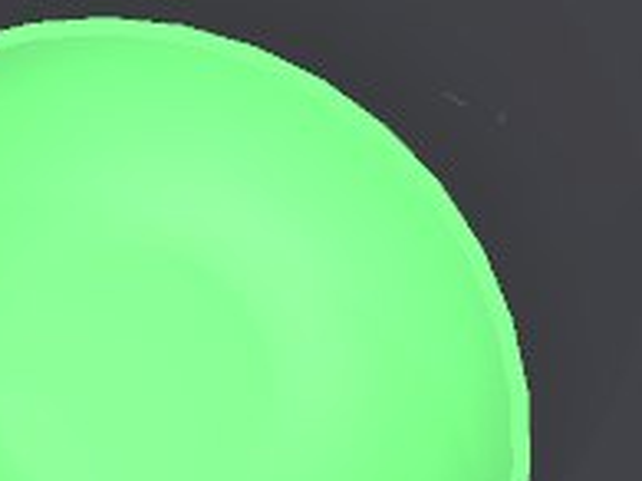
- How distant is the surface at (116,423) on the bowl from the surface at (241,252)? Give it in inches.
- Approx. 1.9 in.
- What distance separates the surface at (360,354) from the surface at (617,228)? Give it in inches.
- Approx. 2.4 in.
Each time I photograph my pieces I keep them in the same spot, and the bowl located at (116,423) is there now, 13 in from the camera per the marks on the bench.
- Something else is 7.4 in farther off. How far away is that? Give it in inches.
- 20.4 in.
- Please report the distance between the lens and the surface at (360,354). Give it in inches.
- Approx. 12.7 in.
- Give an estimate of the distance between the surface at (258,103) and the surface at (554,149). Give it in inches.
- Approx. 2.8 in.
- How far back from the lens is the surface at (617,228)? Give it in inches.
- Approx. 12.9 in.
